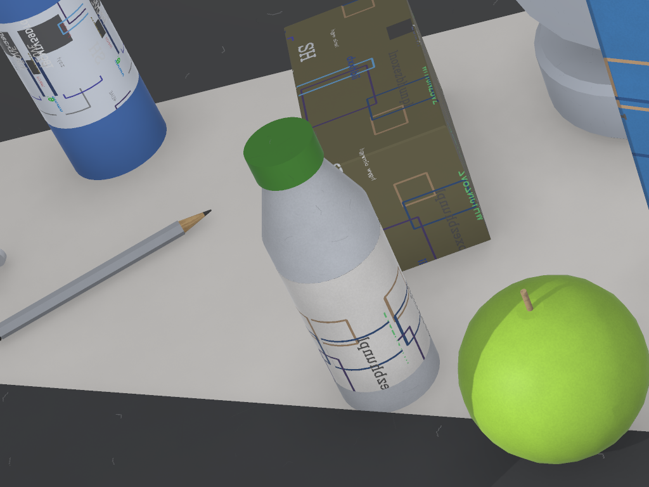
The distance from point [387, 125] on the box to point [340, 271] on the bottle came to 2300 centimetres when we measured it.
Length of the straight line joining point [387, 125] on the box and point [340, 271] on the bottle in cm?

Roughly 10.9 centimetres. The 2300 centimetres figure must have the wrong number or unit.

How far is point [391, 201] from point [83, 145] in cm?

23.5 centimetres.

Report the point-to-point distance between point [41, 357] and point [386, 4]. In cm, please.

25.4 centimetres.

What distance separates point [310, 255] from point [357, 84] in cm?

14.8 centimetres.

